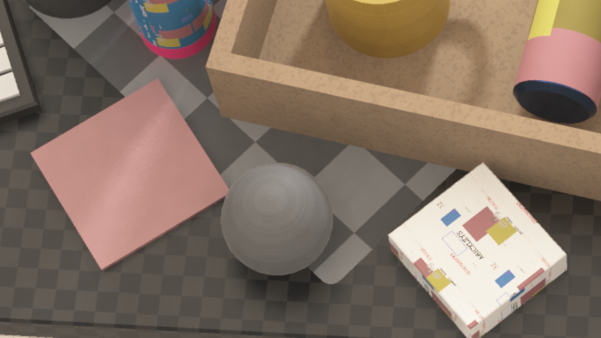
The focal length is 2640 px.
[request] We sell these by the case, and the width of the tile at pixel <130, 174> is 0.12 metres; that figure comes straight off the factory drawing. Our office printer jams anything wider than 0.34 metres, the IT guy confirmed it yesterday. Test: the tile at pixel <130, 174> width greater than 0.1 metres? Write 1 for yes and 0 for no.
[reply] 1
